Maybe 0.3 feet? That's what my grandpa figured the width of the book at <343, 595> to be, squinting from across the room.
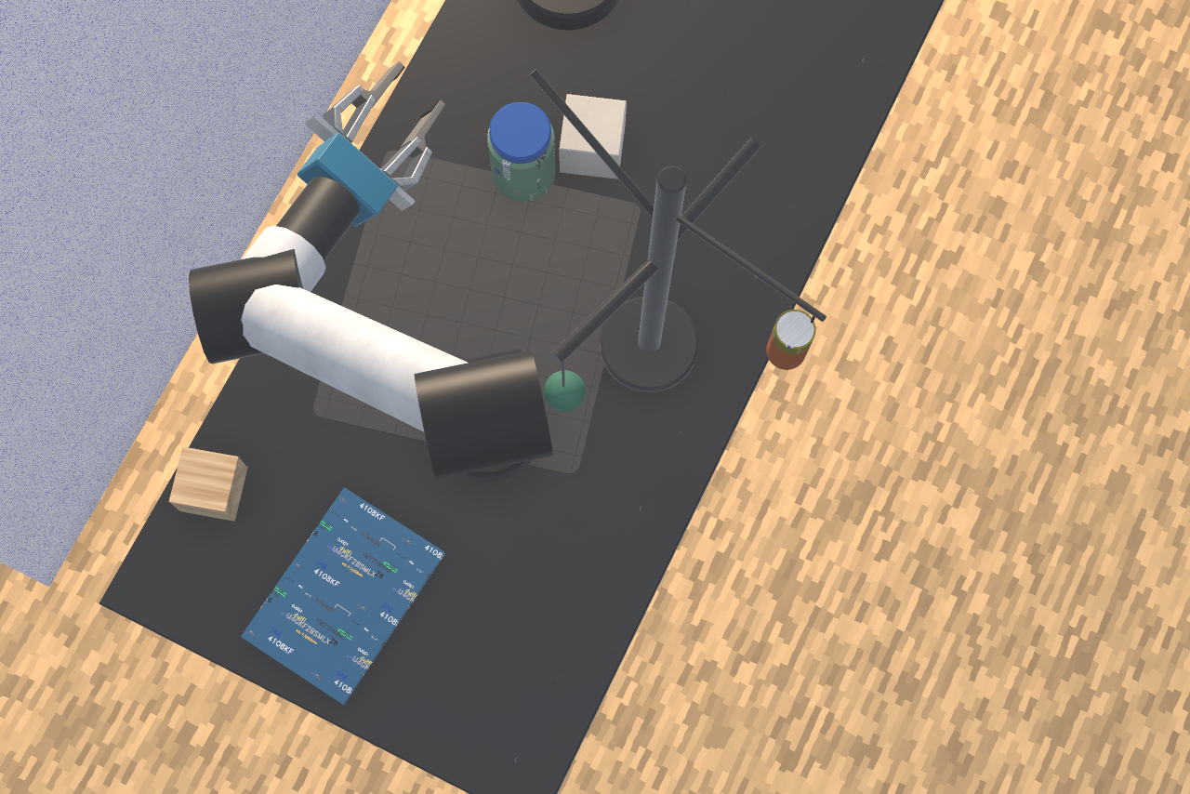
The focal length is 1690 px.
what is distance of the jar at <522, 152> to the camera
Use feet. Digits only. 5.6
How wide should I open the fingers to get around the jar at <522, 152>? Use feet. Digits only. 0.2
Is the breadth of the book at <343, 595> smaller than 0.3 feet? no
